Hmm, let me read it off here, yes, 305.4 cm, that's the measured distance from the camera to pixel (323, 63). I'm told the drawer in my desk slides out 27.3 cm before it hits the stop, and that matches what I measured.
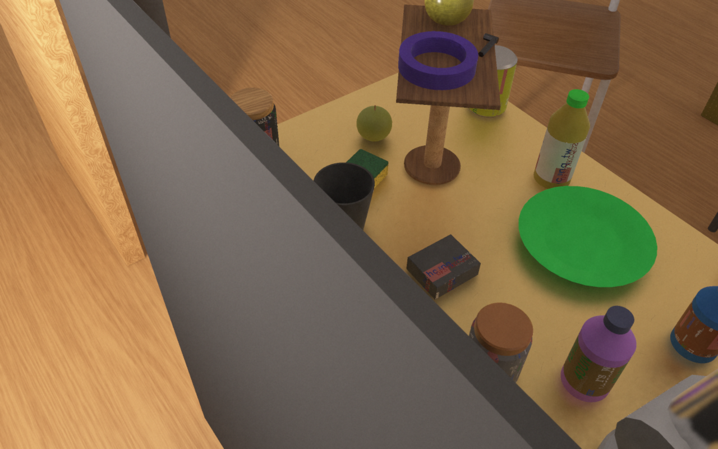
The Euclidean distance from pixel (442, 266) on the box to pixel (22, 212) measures 193.1 cm.
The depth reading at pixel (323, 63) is 305.4 cm.
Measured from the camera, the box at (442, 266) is 100.1 cm away.
